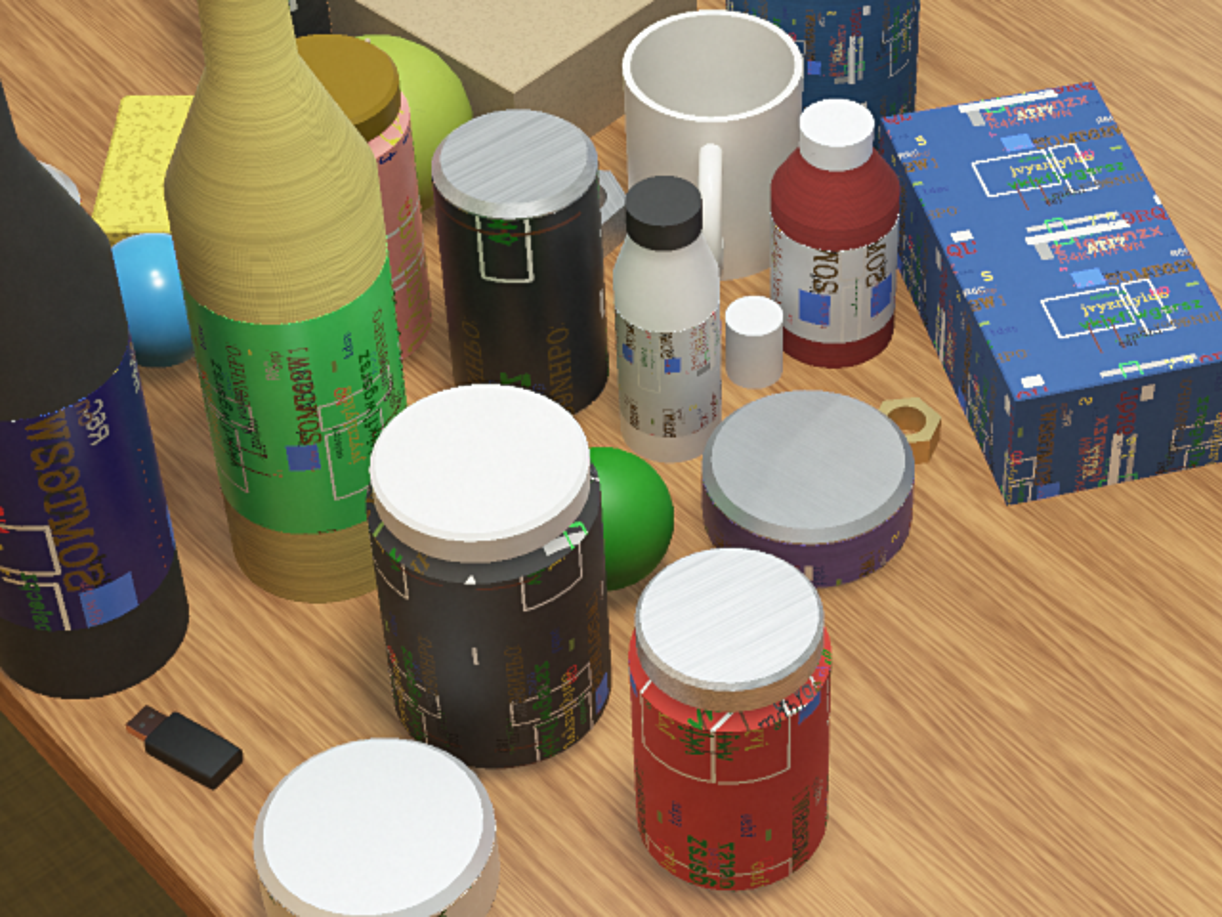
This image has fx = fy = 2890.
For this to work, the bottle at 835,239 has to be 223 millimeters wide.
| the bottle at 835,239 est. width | 53 millimeters |
